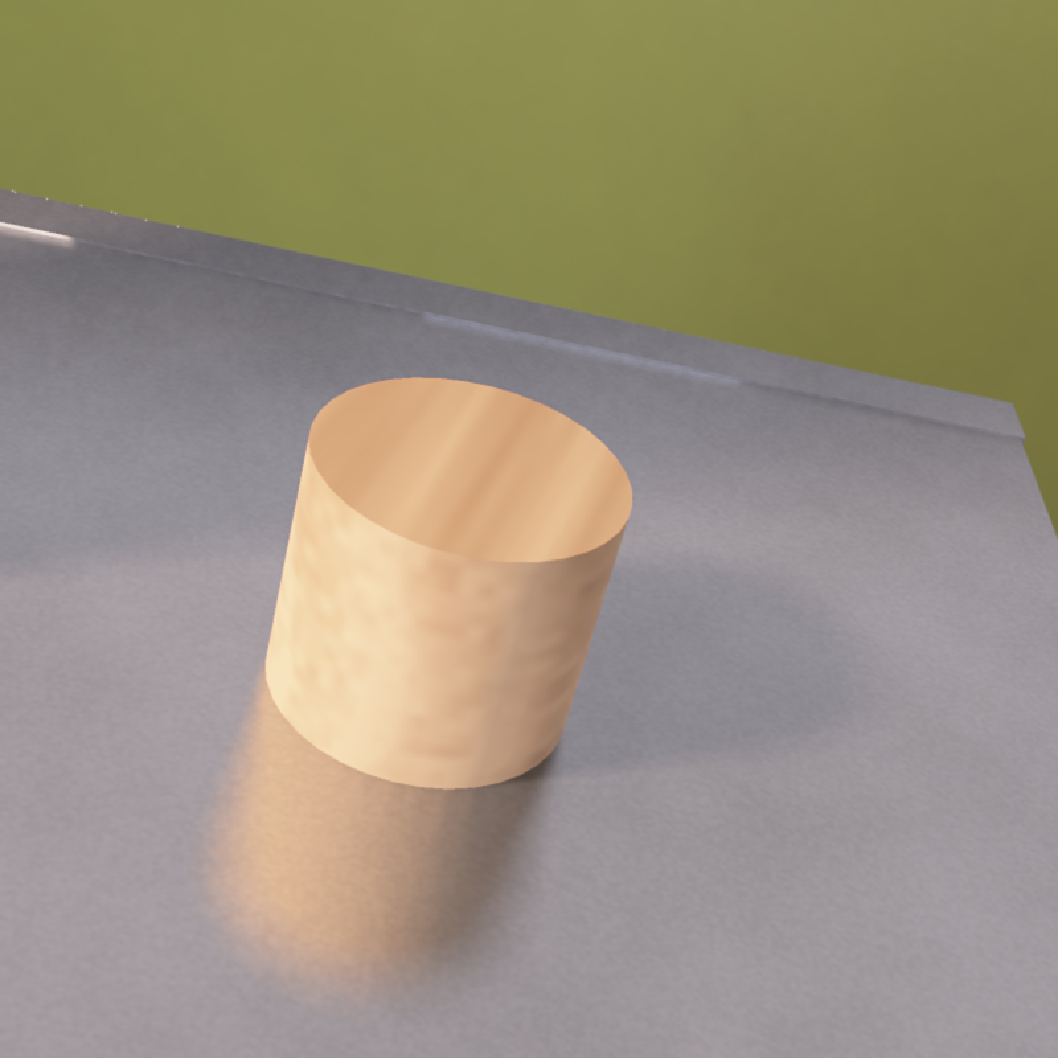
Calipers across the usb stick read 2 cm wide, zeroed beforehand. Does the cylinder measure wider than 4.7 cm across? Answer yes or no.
No.
